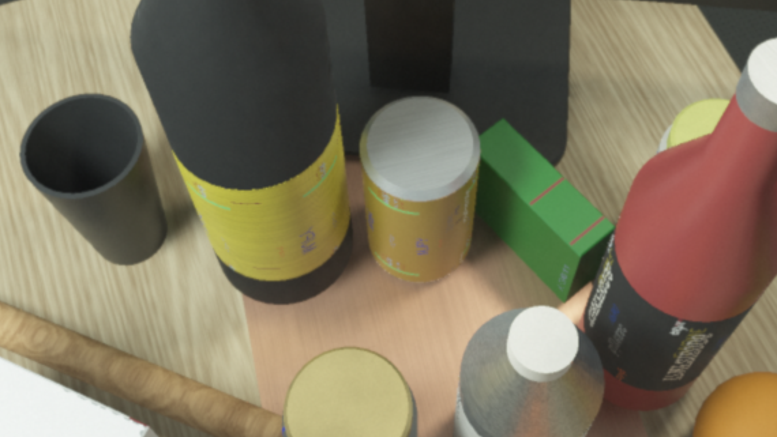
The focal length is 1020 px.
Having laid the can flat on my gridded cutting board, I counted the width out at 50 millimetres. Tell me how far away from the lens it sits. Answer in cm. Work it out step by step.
True span ≈ 5.0 cm (from the question)
Edge pixels: (364, 189), (475, 189)
Apparent span = 475 - 364 = 111 px
Distance = focal length × true span / apparent span = 1020 × 5.0 / 111 = 45.9 cm
